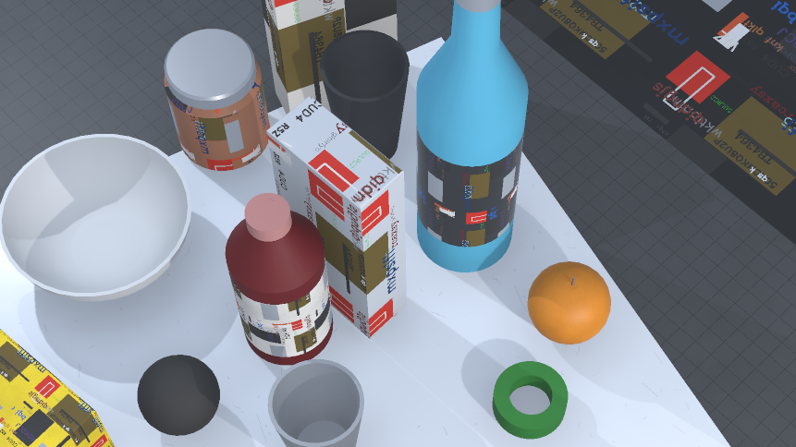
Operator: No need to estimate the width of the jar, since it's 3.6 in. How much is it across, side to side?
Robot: 3.6 in
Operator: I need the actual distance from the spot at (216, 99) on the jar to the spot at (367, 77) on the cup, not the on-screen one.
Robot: about 6.5 in
